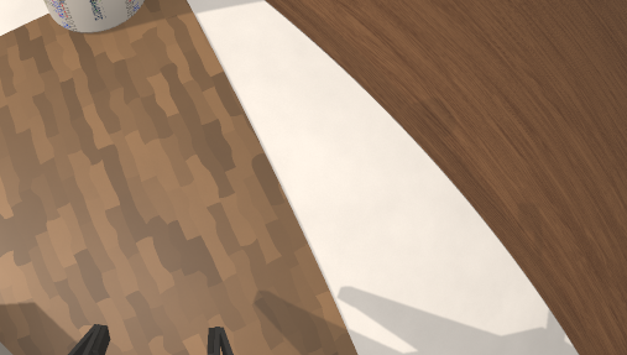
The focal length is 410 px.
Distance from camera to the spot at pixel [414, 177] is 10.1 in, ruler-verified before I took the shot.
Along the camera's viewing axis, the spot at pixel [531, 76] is 64.3 in out.
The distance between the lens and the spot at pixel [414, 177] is 10.1 in.
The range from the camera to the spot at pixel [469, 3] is 63.5 in.
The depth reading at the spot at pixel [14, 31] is 7.8 in.
